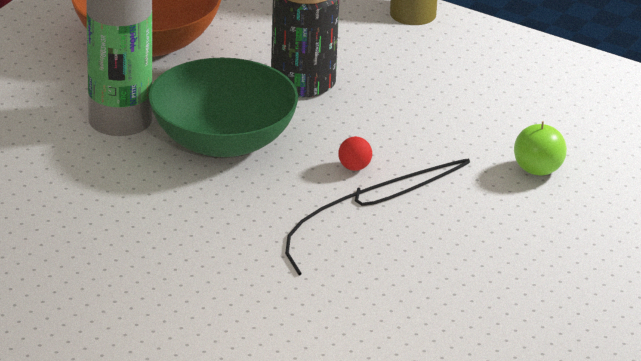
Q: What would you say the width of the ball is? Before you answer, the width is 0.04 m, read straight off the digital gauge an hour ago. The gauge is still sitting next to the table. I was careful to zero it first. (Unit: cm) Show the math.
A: Actual size ~ 4.0 cm (your figure)
So the width is 4.0 cm.
